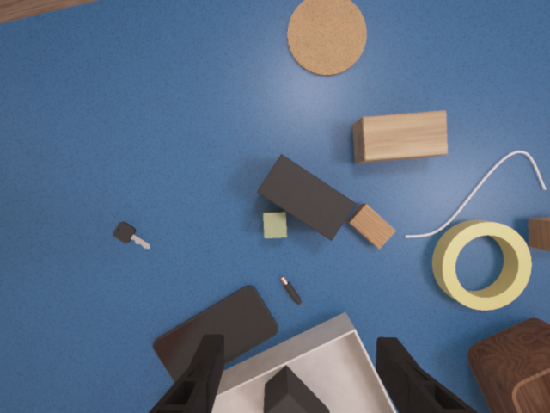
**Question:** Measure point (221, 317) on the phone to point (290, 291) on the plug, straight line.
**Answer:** Just about 94 millimetres.

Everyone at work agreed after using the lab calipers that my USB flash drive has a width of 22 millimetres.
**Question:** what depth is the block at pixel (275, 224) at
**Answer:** It's roughly 350 millimetres from the lens.

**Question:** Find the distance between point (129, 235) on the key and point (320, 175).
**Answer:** It comes to 250 millimetres.

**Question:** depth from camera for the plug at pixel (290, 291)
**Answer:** Close to 386 millimetres.

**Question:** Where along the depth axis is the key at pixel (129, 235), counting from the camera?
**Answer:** 387 millimetres.

